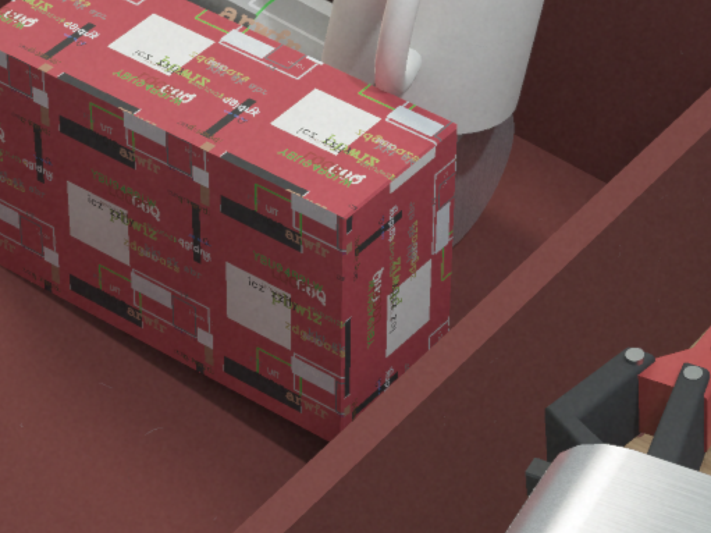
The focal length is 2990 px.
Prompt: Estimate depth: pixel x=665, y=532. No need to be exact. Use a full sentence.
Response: In camera coordinates, pixel x=665, y=532 has a depth of 26 inches.

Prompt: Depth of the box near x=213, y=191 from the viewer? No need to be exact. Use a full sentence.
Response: Measured from the camera, the box near x=213, y=191 is 37 inches away.

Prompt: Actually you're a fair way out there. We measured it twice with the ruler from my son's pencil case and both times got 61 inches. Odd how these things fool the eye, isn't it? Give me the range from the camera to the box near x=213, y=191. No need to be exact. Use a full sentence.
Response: The depth at the box near x=213, y=191 is 61 inches.

